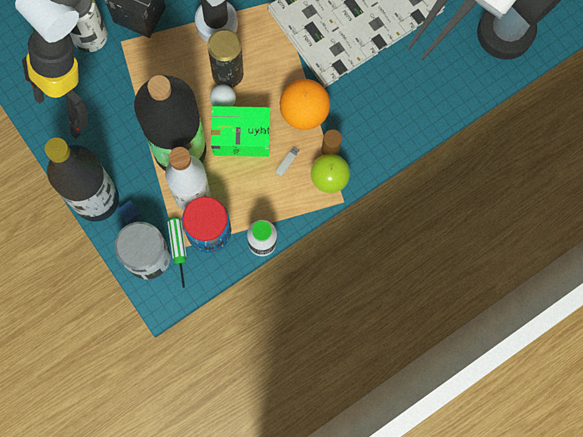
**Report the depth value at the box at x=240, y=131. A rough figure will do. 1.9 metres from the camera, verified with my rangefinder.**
1.9 metres

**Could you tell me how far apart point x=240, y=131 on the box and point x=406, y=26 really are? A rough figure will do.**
0.4 metres

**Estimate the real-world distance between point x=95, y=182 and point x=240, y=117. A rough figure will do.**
0.3 metres

